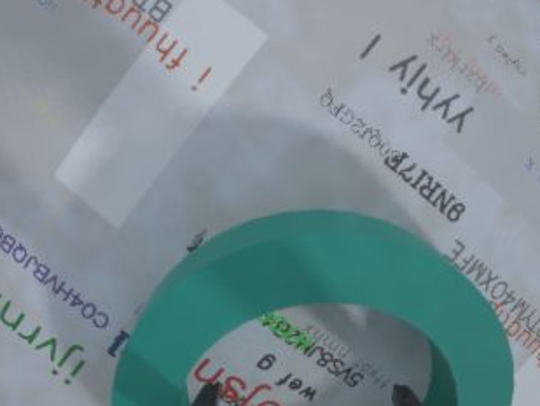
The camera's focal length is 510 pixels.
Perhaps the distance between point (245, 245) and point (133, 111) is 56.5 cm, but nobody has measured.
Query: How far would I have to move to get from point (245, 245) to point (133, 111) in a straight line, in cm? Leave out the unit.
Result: 4.9
